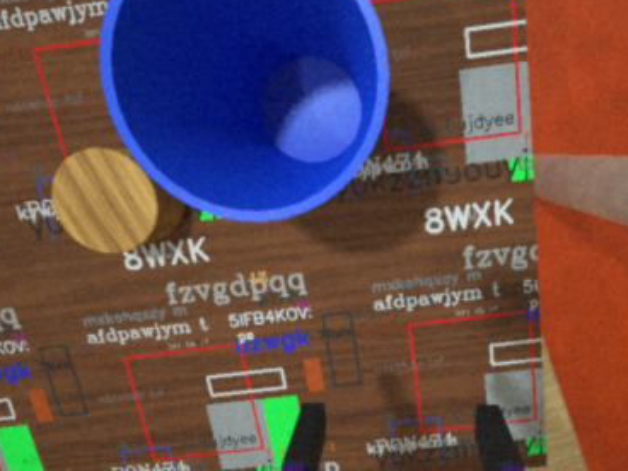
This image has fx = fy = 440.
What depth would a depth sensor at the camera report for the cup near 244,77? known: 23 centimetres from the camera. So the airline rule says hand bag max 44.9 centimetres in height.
23 centimetres
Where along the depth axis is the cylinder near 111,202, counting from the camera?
about 25.4 centimetres
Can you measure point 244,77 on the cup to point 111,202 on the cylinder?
about 9.6 centimetres
